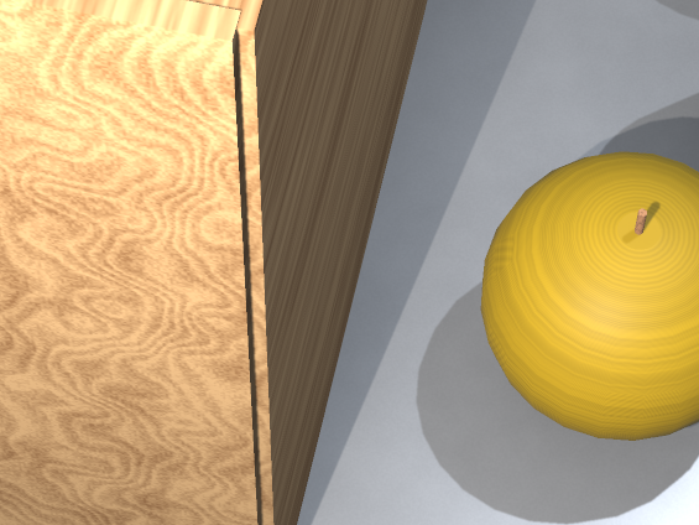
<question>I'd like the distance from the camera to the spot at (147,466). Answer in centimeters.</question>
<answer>72.2 centimeters.</answer>
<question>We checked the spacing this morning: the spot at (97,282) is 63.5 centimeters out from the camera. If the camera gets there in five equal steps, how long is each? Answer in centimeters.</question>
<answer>12.7 centimeters.</answer>
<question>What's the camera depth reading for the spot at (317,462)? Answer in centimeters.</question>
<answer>82 centimeters.</answer>
